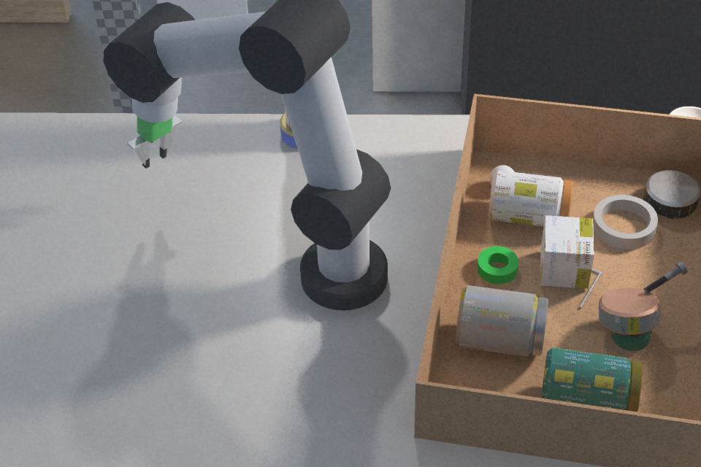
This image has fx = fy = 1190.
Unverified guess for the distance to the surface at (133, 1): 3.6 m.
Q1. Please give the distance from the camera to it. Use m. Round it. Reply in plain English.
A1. The scene depth at the surface at (133, 1) is 3.1 m.

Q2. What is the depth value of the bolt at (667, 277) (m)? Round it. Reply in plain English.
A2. The scene depth at the bolt at (667, 277) is 1.7 m.

